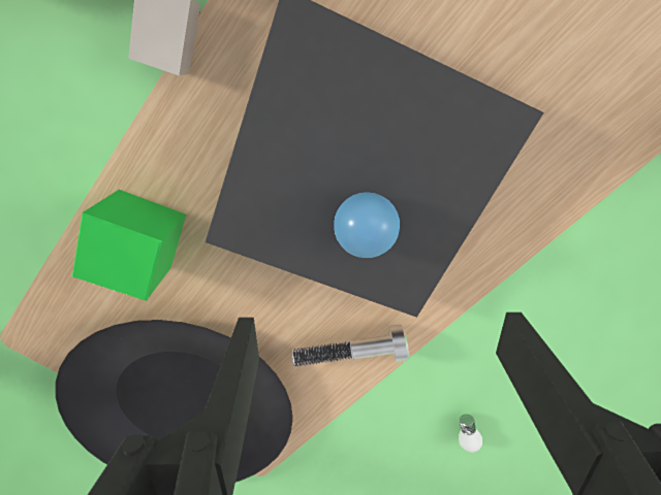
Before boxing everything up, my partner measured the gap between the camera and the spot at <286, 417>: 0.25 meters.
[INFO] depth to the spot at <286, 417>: 0.25 meters
